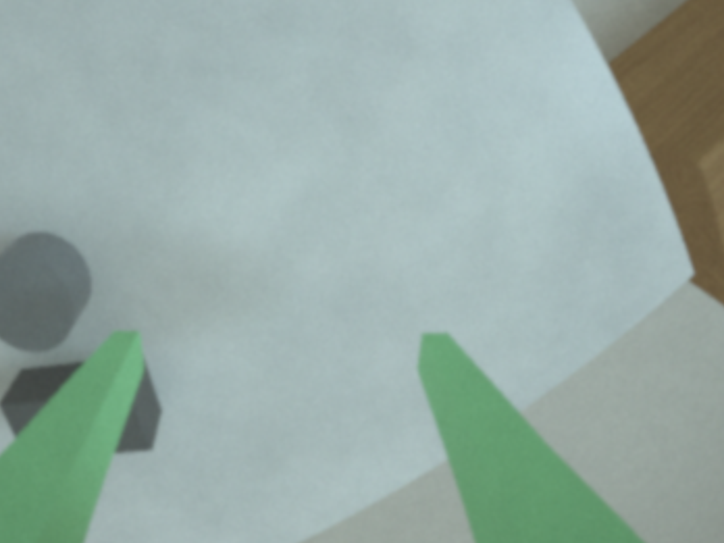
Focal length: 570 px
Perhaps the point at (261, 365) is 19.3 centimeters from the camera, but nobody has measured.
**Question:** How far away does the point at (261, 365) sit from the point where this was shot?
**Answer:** 21.6 centimeters from the camera.

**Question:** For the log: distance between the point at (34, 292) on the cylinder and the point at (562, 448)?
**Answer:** I'd say 162.2 centimeters.

